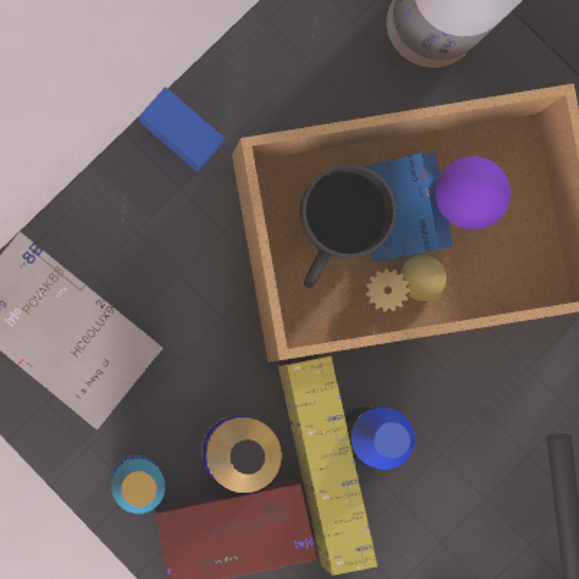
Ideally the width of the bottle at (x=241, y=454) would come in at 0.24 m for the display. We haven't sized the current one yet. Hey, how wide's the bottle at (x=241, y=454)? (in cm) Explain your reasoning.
Depth ≈ 159.9 cm
Endpoints: (202, 454), (280, 454)
Apparent span = 280 − 202 = 78 px
Focal length ≈ 1810 px
True span = depth × apparent span / focal length = 159.9 × 78 / 1810 = 6.9 cm
